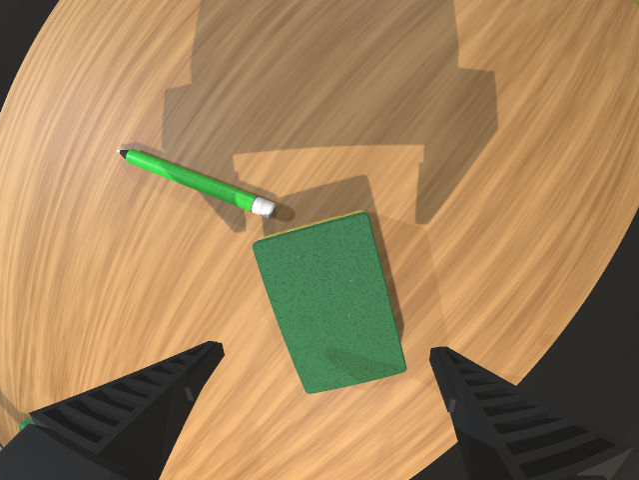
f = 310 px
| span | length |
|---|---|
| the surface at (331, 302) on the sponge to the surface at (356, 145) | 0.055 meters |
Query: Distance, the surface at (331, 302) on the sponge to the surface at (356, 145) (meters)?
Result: 0.055
